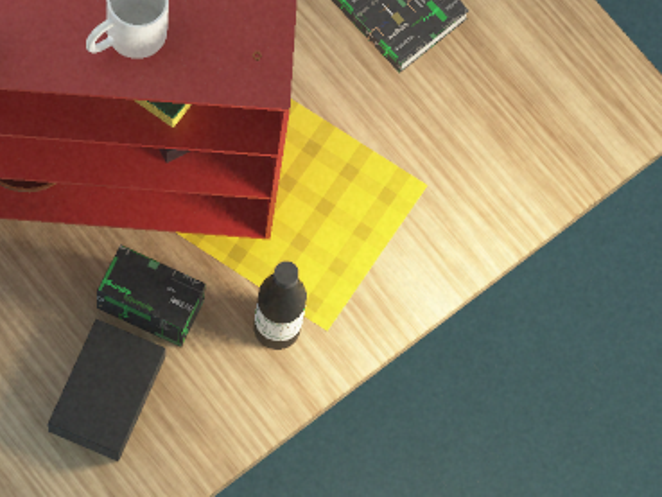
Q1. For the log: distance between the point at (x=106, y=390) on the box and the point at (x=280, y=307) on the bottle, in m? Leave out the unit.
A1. 0.25

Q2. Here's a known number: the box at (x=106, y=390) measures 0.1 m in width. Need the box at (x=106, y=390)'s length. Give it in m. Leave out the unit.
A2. 0.16

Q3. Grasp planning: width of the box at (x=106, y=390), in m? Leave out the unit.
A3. 0.1

